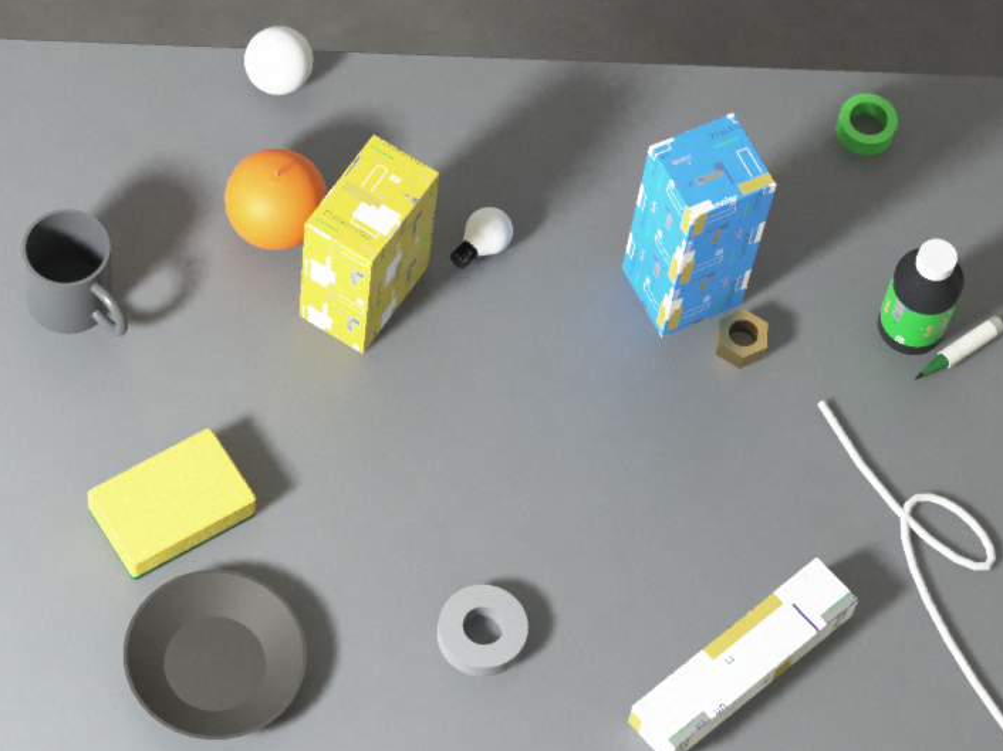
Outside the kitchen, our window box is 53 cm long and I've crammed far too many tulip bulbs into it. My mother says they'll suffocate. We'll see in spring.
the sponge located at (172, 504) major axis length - 12 cm.
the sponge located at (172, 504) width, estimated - 8 cm.
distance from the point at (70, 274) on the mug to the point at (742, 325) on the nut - 55 cm.
